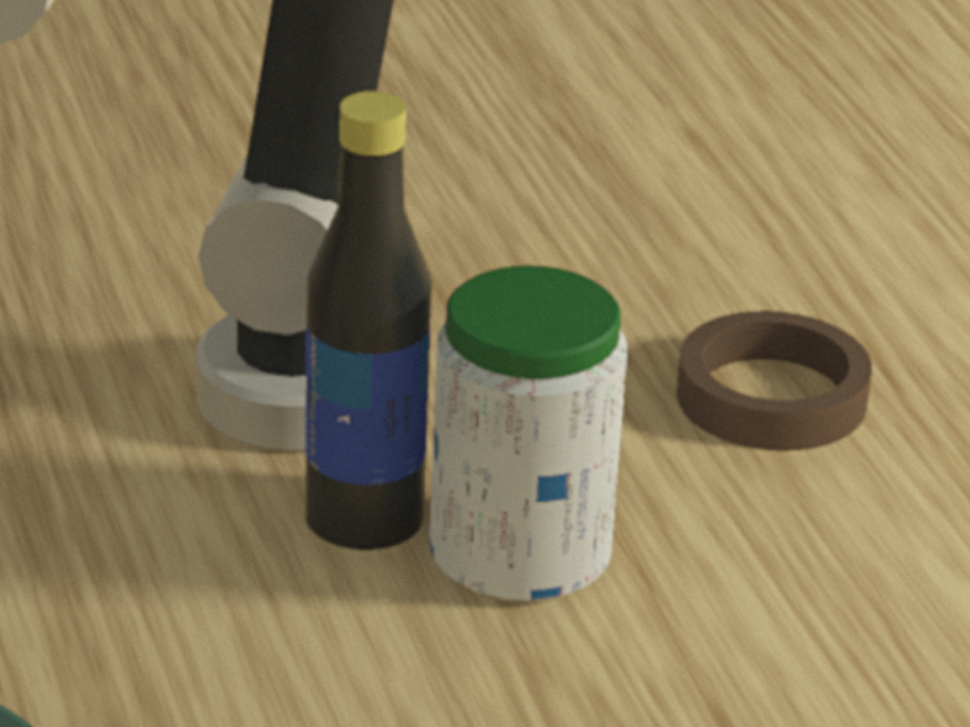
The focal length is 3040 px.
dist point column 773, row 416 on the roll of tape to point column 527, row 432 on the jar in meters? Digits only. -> 0.21
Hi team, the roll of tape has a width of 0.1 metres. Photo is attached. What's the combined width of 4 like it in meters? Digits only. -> 0.4
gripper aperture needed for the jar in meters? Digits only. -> 0.09
